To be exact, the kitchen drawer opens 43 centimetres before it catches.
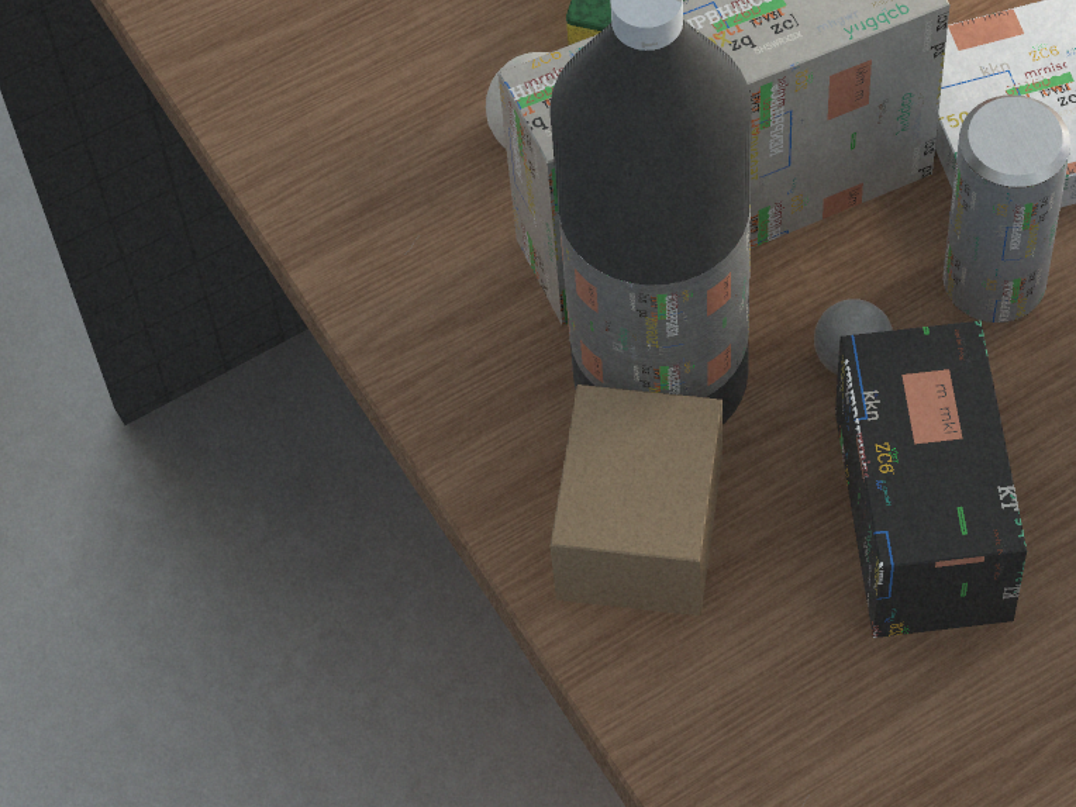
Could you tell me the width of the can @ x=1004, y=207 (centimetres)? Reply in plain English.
Close to 5 centimetres.
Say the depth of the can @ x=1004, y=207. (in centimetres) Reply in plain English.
Its depth is about 143 centimetres.
